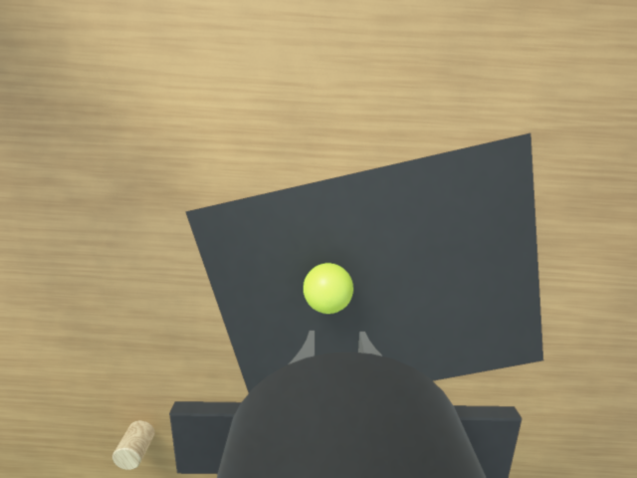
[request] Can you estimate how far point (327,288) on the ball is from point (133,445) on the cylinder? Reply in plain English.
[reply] Just about 24 centimetres.
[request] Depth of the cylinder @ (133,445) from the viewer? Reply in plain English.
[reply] Depth: 35.6 centimetres.
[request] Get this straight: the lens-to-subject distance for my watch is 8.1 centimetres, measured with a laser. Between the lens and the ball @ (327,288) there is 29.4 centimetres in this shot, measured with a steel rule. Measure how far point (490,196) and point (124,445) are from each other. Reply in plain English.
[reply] It comes to 38.4 centimetres.
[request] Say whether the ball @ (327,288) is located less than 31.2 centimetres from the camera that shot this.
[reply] yes
